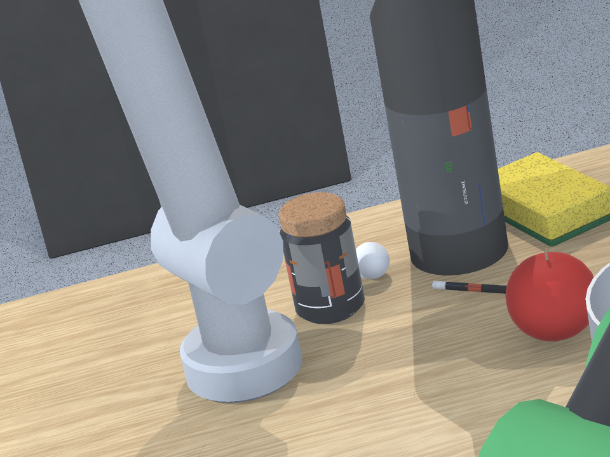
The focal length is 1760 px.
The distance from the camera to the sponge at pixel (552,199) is 1.55 m.
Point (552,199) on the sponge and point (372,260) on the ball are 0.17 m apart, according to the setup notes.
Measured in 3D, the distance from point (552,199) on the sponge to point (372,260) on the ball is 0.17 m.
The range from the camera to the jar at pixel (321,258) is 1.45 m.
